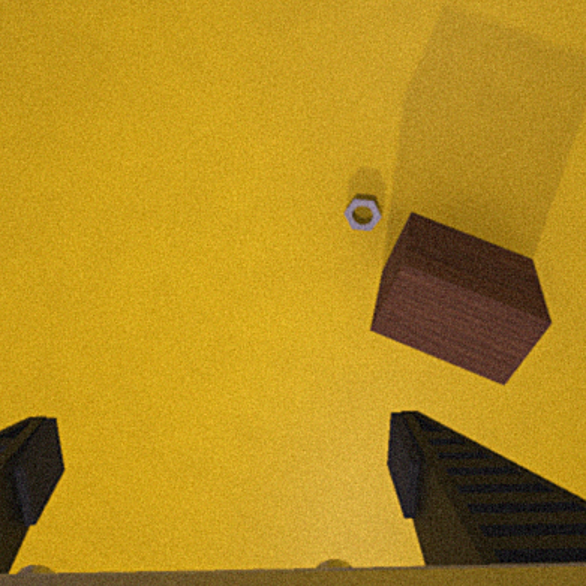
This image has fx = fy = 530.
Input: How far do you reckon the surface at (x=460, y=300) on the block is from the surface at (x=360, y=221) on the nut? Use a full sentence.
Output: The distance from the surface at (x=460, y=300) on the block to the surface at (x=360, y=221) on the nut is 71 millimetres.
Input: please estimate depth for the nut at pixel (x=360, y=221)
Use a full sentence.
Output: Relative to the camera, the nut at pixel (x=360, y=221) sits at a depth of 269 millimetres.
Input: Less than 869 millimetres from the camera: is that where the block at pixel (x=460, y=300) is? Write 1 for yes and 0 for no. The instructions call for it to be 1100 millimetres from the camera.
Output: 1
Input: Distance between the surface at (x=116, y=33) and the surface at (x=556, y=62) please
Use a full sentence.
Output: Between the surface at (x=116, y=33) and the surface at (x=556, y=62), the distance is 199 millimetres.
